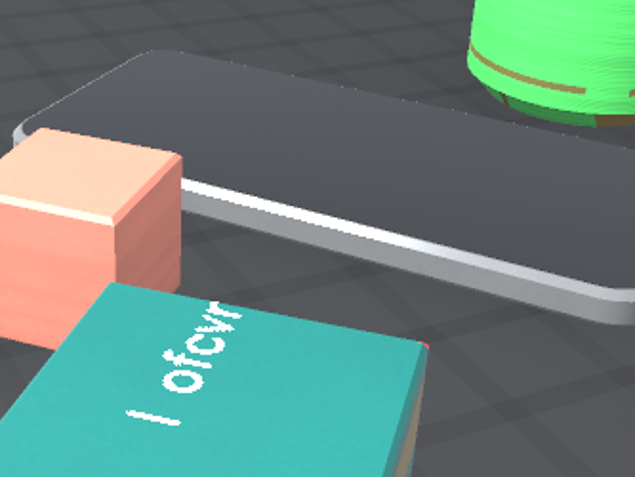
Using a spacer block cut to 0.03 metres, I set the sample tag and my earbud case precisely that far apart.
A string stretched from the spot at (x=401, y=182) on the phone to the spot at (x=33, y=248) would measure 0.09 metres.
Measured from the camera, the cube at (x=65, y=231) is 0.19 metres away.
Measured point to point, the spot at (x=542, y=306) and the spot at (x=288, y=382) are 0.1 metres apart.
